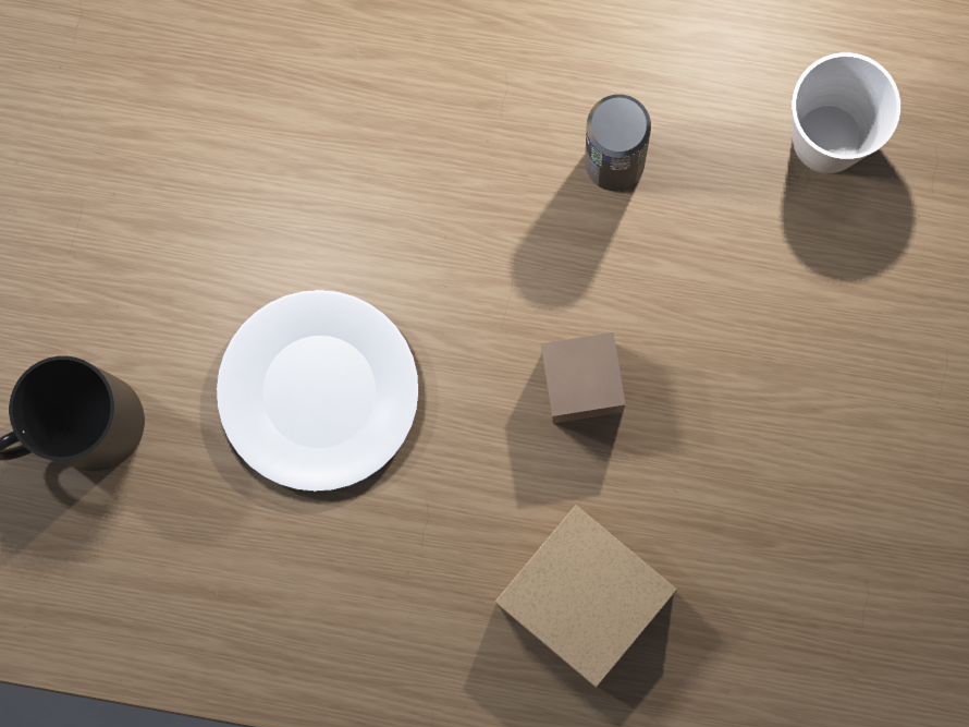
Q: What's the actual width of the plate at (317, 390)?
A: 17 centimeters
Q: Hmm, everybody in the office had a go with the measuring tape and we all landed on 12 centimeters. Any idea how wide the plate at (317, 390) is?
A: 12 centimeters
